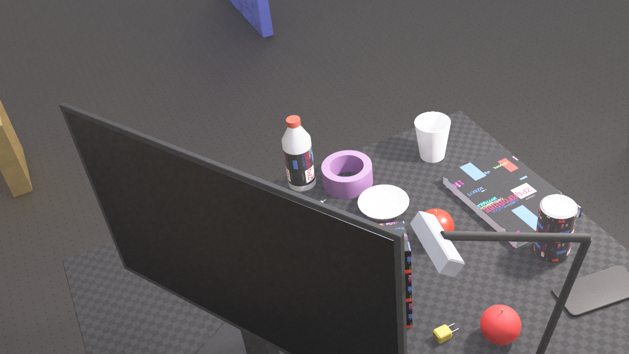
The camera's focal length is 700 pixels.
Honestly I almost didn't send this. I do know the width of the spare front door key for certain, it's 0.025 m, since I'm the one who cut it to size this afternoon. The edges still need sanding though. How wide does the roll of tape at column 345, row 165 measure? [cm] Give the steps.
Depth ≈ 152.3 cm
Edge pixels: (322, 177), (372, 171)
Size in the image = √((372 − 322)² + (177 − 171)²) = 50 px
Real size = depth × size in the image ÷ focal length = 152.3 × 50 ÷ 700 = 10.9 cm
